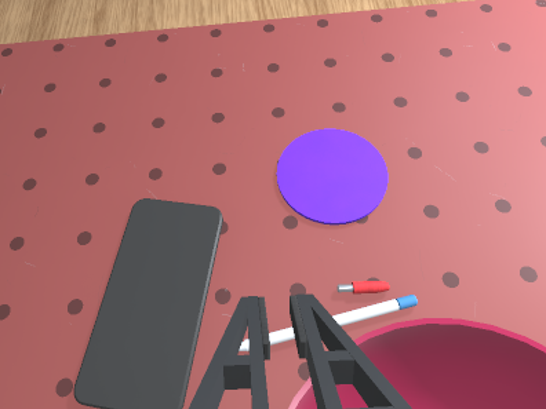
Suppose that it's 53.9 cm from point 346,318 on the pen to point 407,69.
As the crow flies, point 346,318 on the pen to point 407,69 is 53.9 cm.
